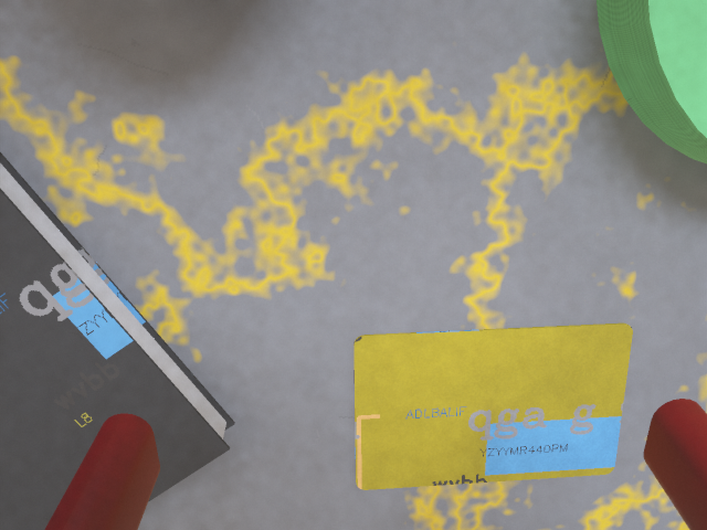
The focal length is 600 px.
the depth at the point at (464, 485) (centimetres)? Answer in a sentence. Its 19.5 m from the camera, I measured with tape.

Roughly 19.5 cm. The 19.5 m figure must have the wrong number or unit.

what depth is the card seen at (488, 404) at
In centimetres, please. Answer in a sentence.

It's about 18.6 cm away.

